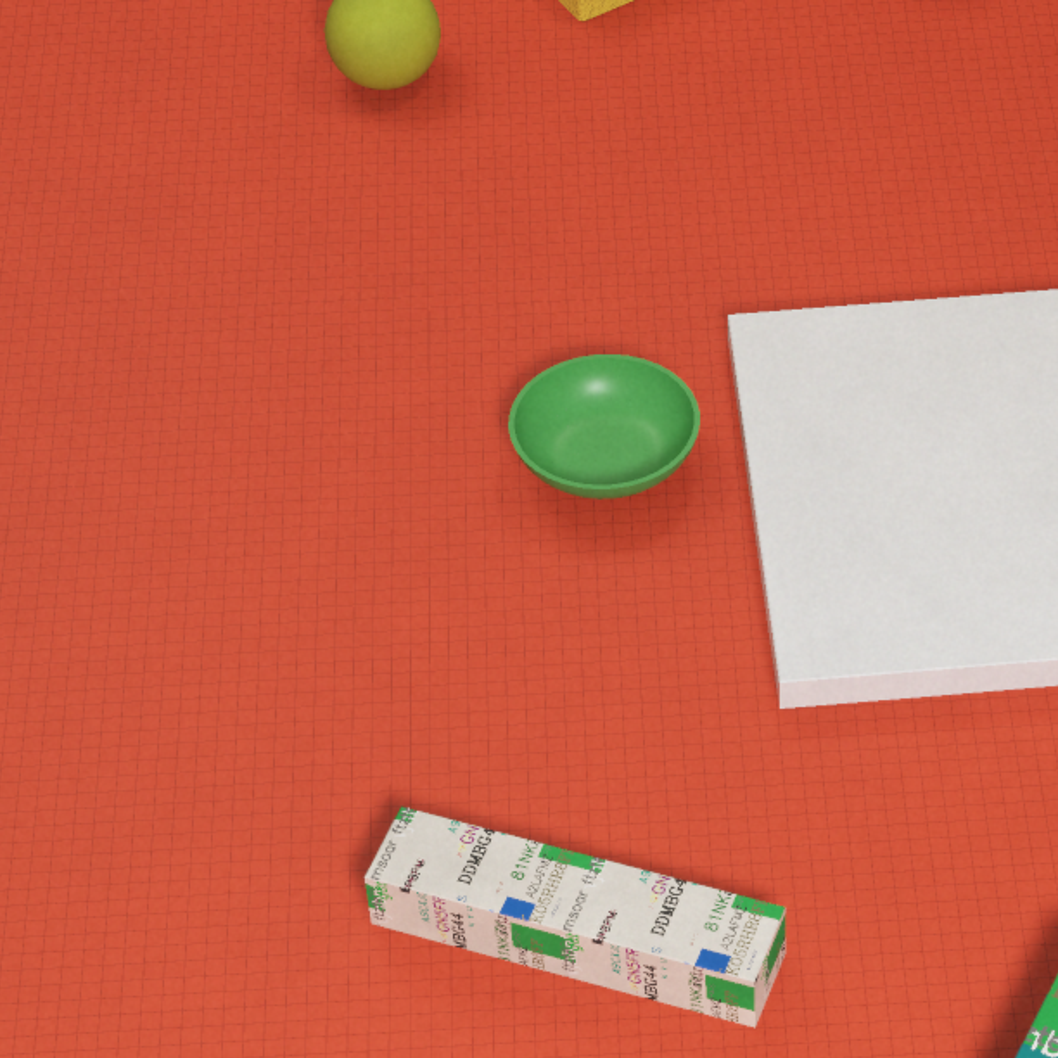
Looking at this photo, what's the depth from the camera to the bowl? 1.78 m
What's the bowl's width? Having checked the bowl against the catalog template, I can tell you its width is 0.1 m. 0.1 m
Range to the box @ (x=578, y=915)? 1.57 m
